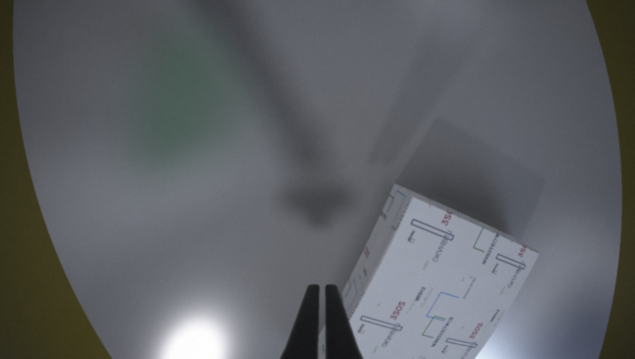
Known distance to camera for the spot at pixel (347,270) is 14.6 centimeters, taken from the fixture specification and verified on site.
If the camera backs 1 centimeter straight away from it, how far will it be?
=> 15.6 centimeters
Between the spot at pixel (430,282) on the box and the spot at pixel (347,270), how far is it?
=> 4.4 centimeters
